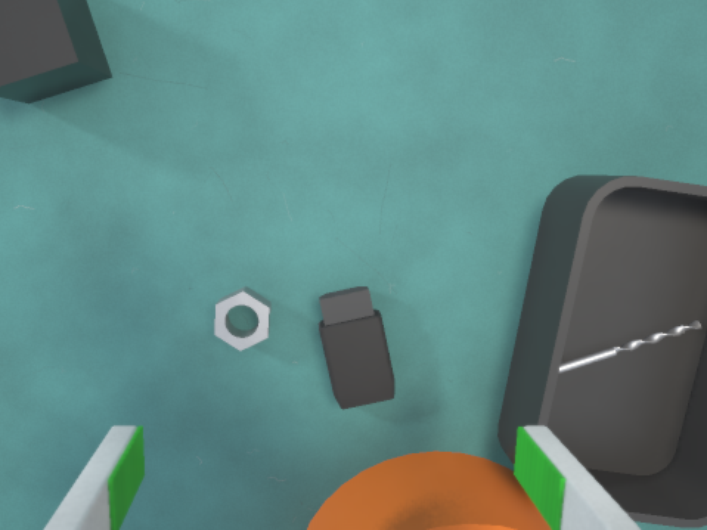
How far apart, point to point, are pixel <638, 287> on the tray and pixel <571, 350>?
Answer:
Roughly 3.3 cm in a straight line.
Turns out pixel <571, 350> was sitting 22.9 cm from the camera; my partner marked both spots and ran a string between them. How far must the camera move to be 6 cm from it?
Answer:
It works out to 16.9 cm.
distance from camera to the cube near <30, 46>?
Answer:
That's 17 cm.
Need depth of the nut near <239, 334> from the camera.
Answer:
21.5 cm from the camera.
